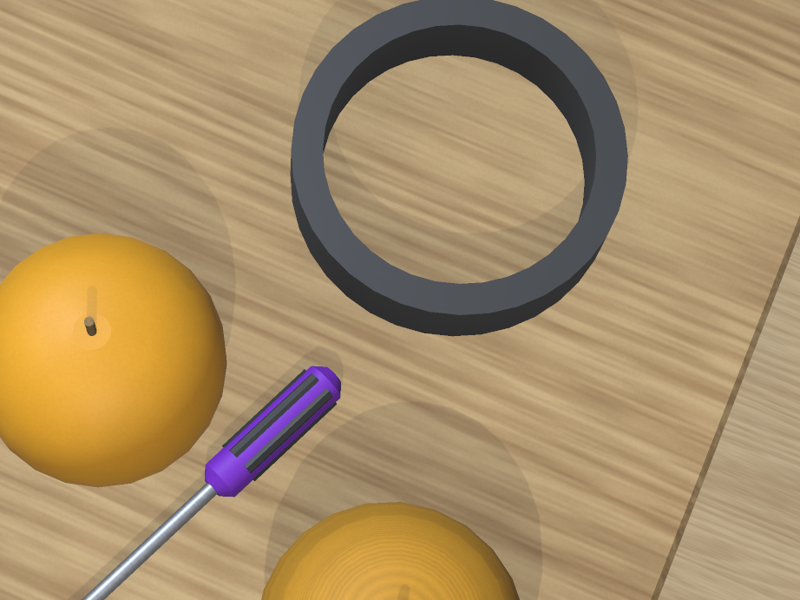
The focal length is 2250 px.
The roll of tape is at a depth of 0.645 m.
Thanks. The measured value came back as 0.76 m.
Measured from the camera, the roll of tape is 0.76 m away.
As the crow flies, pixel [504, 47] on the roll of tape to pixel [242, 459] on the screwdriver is 0.166 m.
